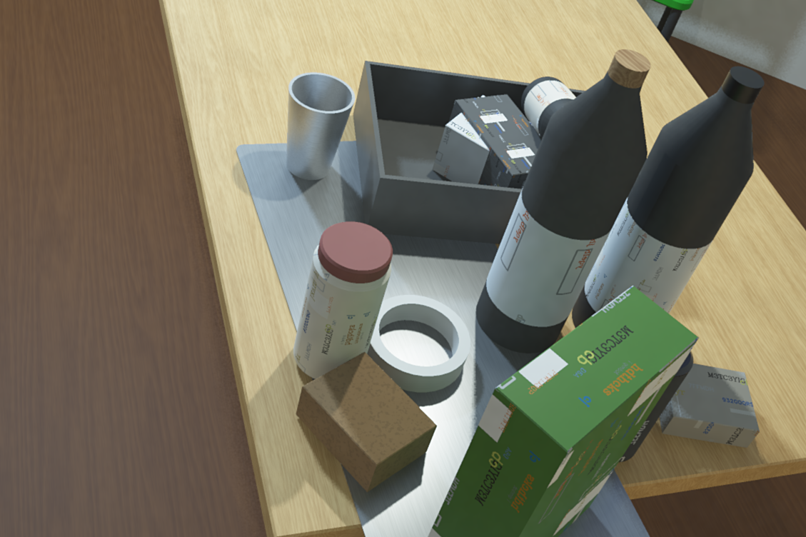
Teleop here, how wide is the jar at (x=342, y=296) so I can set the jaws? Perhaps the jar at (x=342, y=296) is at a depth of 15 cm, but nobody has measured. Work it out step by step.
Distance ≈ 82.1 cm
Opposite edges: (304, 293), (379, 310)
Size in the image = sqrt((379 - 304)^2 + (310 - 293)^2) = 77 px
Focal length ≈ 990 px
Actual size = distance * size in the image / focal length = 82.1 * 77 / 990 = 6.4 cm
